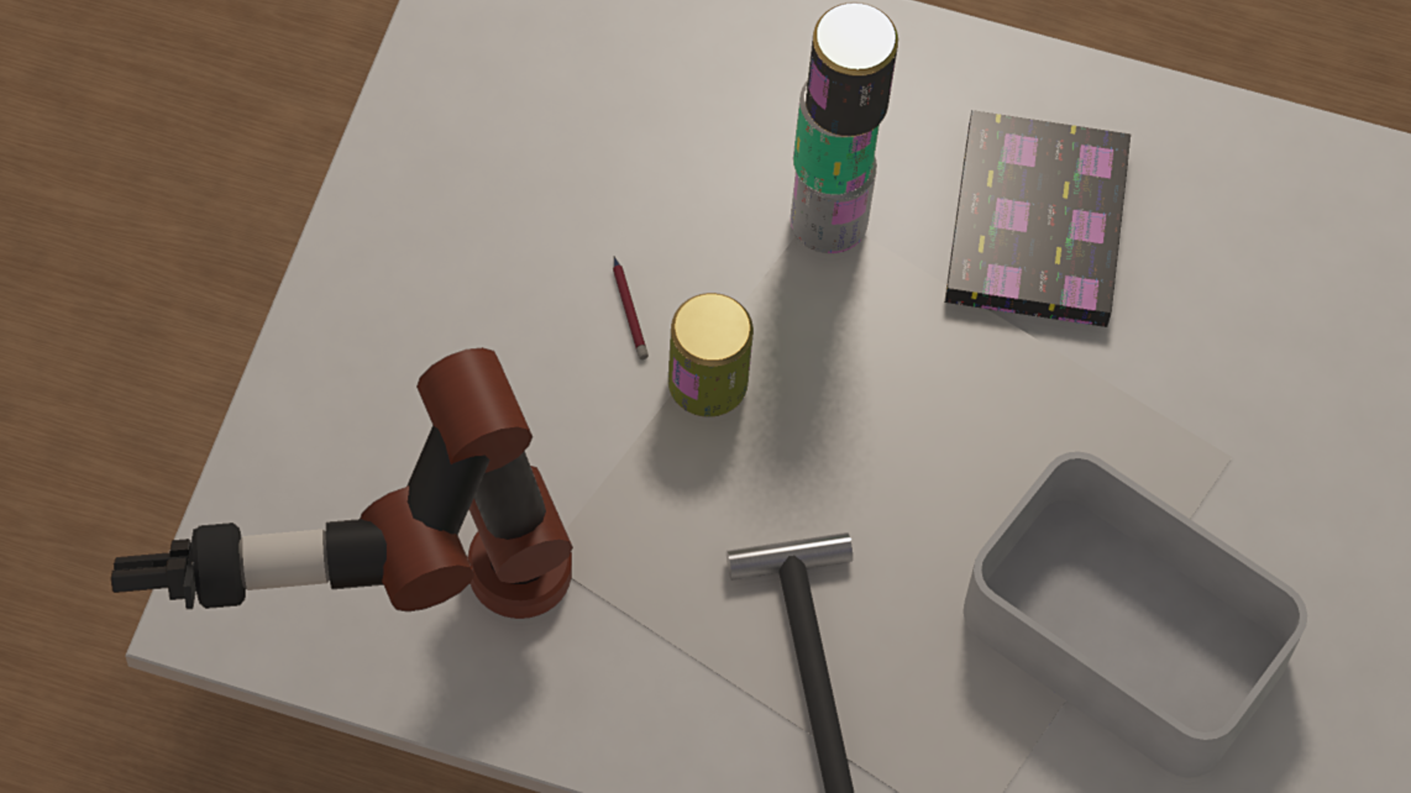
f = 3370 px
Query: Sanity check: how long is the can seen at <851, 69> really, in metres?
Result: Around 0.12 m
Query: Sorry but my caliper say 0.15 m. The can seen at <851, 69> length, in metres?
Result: 0.15 m
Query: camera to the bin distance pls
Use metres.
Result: Around 3.66 m
